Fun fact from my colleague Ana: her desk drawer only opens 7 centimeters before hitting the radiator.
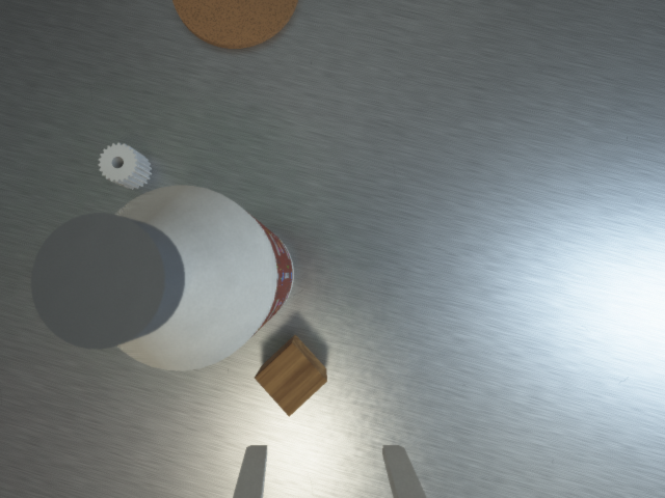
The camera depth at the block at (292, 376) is 22.1 centimeters.
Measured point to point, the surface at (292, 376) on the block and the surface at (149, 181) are 15.5 centimeters apart.
